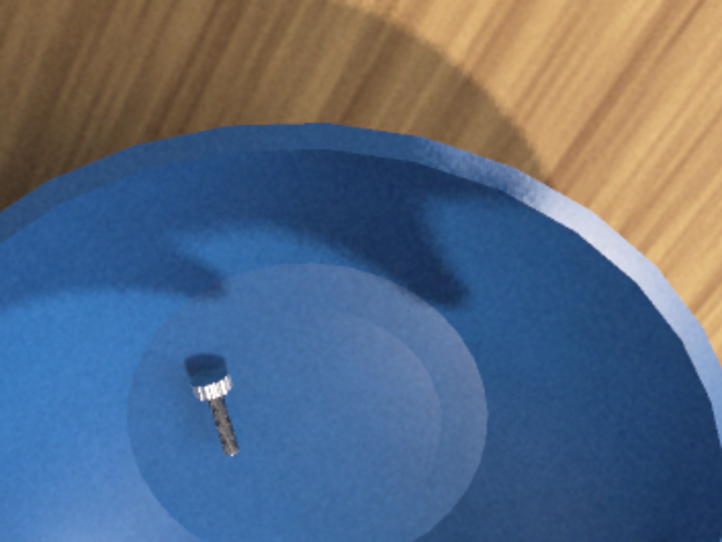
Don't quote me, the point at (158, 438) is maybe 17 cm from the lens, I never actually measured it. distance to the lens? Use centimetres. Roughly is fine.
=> 14 cm
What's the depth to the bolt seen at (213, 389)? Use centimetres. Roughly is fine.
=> 13 cm
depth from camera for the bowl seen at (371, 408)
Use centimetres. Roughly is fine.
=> 14 cm
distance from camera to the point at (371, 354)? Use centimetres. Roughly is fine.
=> 13 cm
